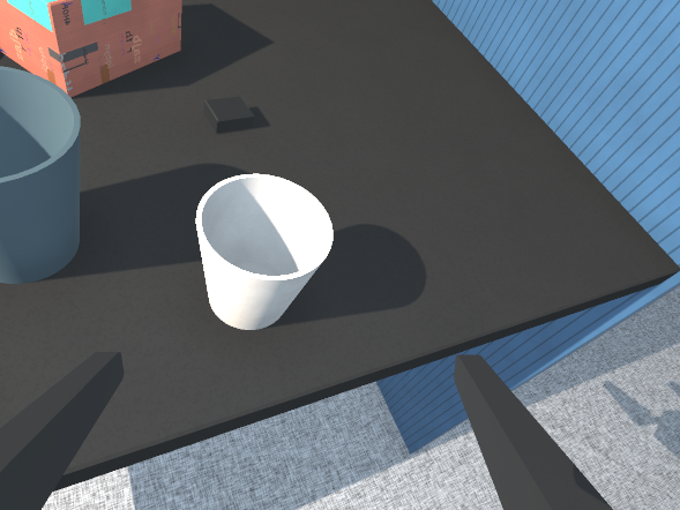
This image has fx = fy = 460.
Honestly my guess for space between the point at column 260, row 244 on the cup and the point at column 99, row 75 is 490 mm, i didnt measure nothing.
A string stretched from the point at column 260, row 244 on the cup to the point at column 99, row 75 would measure 229 mm.
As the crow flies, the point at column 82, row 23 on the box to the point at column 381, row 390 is 952 mm.
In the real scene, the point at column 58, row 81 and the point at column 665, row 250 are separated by 614 mm, point to point.
